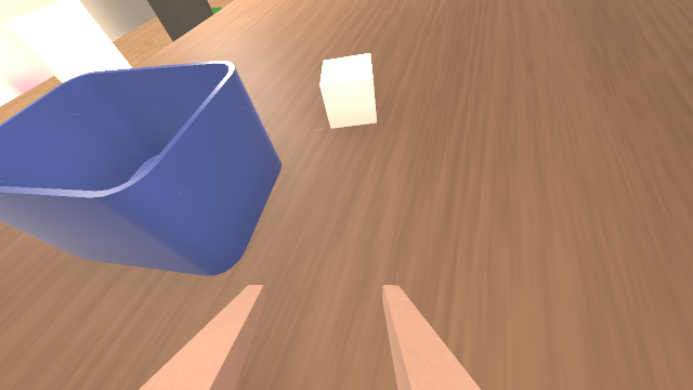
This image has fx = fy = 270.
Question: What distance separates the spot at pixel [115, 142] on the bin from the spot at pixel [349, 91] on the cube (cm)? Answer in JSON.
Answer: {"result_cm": 20.3}

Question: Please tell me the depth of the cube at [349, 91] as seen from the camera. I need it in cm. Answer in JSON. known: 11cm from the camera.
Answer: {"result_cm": 11}

